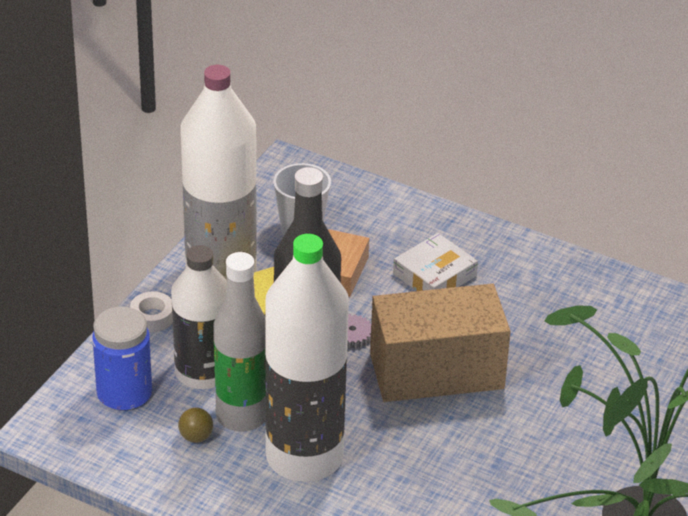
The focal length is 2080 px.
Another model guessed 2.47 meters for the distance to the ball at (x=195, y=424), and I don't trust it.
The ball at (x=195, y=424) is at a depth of 2.33 meters.
